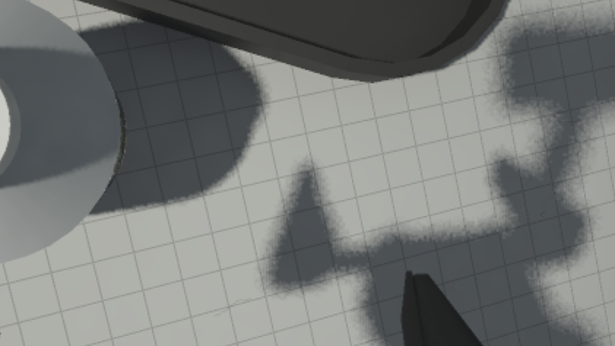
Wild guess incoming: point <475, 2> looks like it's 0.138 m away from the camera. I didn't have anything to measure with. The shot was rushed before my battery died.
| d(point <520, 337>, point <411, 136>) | 0.108 m. |
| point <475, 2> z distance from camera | 0.301 m. |
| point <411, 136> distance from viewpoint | 0.305 m. |
